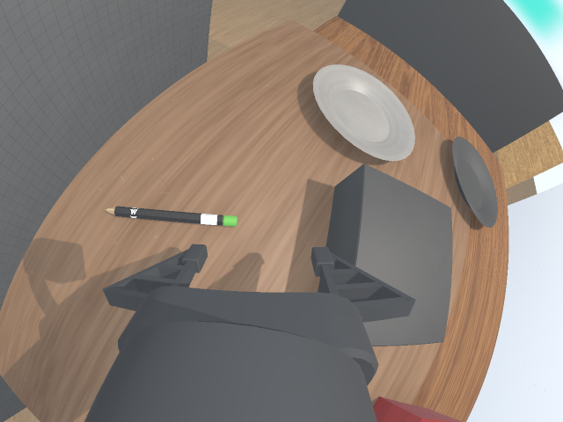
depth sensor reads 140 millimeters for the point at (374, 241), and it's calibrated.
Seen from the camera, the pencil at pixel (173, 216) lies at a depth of 148 millimeters.
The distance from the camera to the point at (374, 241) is 140 millimeters.
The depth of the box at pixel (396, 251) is 143 millimeters.
